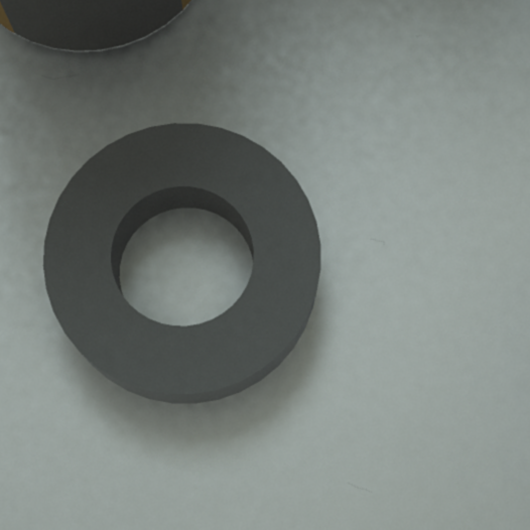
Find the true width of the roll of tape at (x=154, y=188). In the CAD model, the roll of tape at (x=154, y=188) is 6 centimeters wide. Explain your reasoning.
Physical size = 6.0 cm (given)
Answer: 6.0 cm
